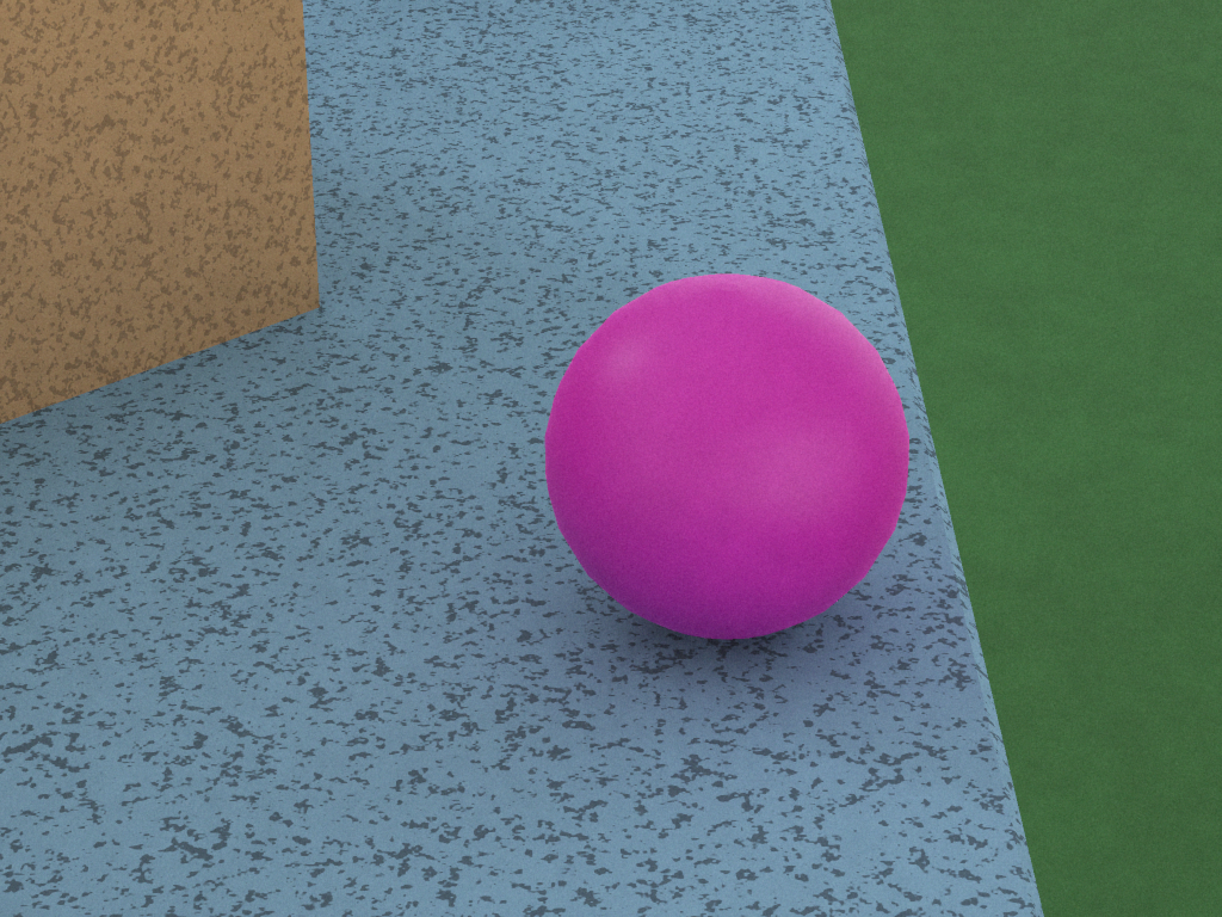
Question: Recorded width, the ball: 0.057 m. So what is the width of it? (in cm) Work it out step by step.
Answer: Actual size ≈ 5.7 cm (from the question)
No estimate is needed, so the answer is 5.7 cm.
